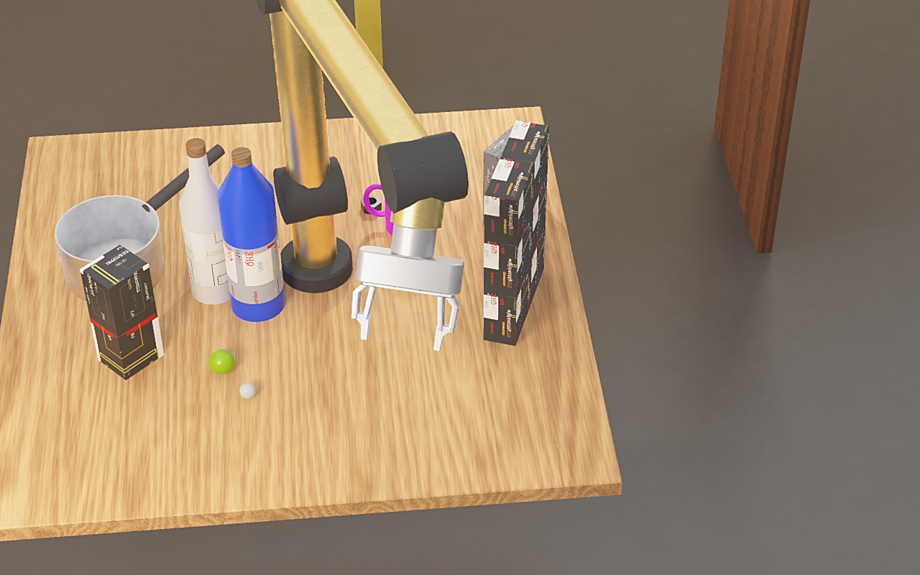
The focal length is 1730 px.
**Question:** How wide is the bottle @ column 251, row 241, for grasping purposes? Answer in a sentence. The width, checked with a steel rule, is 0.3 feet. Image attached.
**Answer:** The width of the bottle @ column 251, row 241 is 0.3 feet.

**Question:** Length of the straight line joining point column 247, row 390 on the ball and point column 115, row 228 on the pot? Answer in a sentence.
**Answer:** The straight-line distance between point column 247, row 390 on the ball and point column 115, row 228 on the pot is 1.6 feet.

